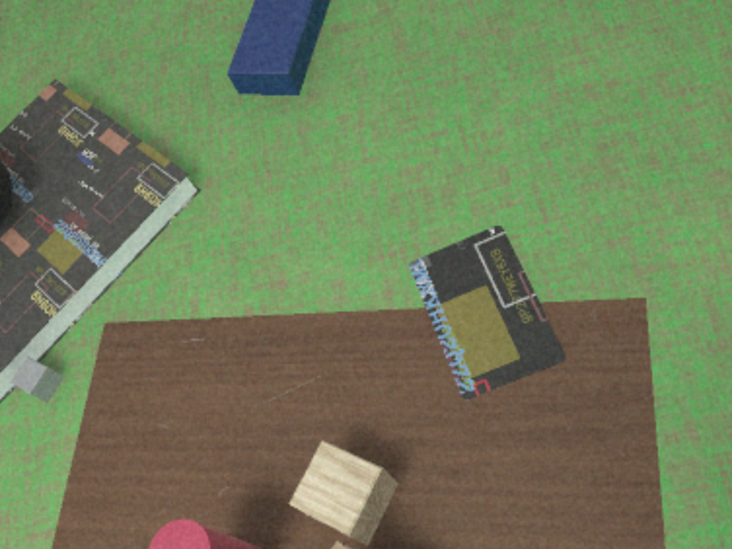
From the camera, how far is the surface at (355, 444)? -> 37.4 centimeters
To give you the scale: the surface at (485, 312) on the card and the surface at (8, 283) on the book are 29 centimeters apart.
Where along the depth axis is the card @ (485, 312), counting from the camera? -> 38.6 centimeters
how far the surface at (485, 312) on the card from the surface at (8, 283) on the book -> 29 centimeters
